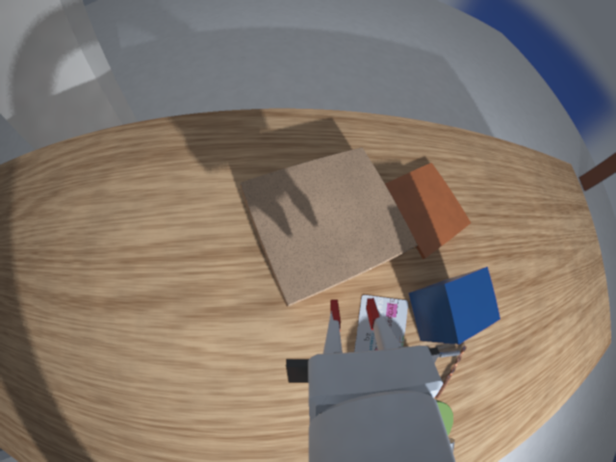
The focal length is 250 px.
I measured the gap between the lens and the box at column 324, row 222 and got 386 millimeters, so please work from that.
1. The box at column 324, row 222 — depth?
386 millimeters
